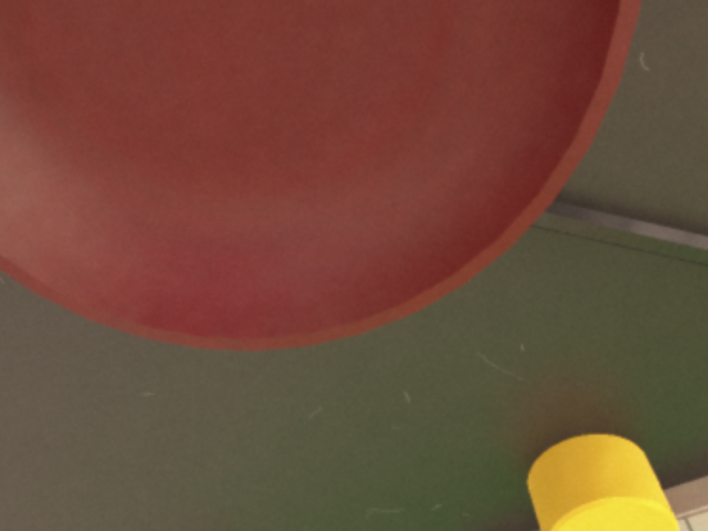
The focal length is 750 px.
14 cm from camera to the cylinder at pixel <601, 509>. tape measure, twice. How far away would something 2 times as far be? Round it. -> 28 cm
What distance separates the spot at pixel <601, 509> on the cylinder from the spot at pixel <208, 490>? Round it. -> Approximately 8 cm
